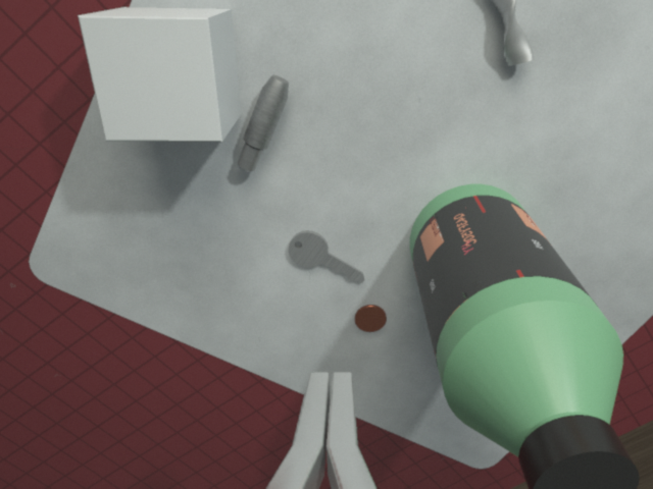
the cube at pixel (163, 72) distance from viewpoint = 20 cm
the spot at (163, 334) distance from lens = 31 cm
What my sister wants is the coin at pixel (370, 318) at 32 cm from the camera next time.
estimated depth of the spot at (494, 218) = 22 cm
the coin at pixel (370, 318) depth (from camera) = 30 cm
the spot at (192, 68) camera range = 20 cm
